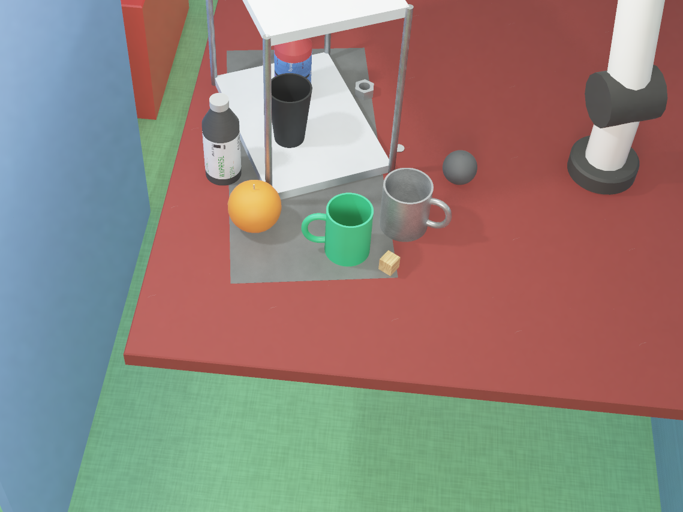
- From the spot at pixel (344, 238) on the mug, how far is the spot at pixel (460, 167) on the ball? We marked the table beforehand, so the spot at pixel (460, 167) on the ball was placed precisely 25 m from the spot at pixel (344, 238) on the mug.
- I think there's been a mix-up: it looks like 25 cm, not 25 m.
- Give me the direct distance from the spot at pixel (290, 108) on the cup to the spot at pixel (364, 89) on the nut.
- Around 25 cm, point to point.
